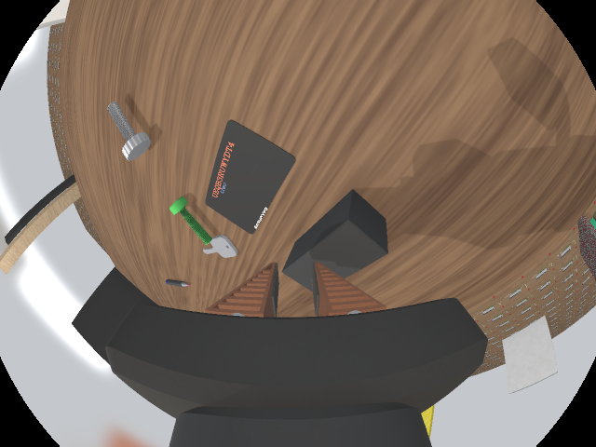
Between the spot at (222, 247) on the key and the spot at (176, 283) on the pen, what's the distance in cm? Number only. 20.9
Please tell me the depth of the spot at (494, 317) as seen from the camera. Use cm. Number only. 96.5
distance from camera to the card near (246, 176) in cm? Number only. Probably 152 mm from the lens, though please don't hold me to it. 14.1
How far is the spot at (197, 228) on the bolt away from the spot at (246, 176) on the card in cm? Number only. 8.3
